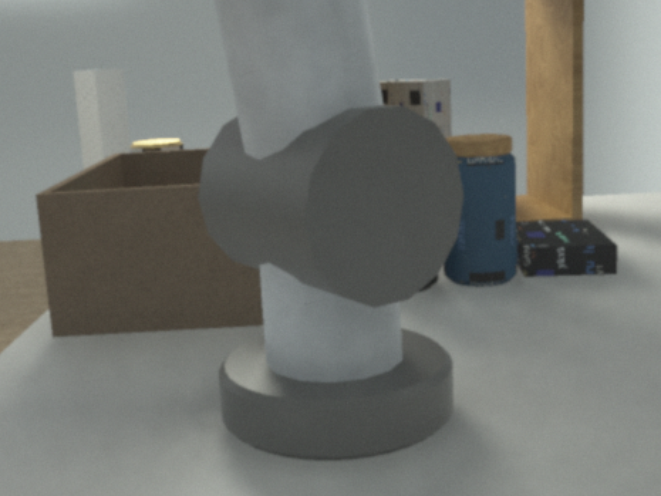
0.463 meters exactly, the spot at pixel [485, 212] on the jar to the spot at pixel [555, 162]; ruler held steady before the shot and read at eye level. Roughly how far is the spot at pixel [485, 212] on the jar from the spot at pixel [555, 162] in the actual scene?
Straight-line distance, the spot at pixel [485, 212] on the jar to the spot at pixel [555, 162]: 0.463 meters.
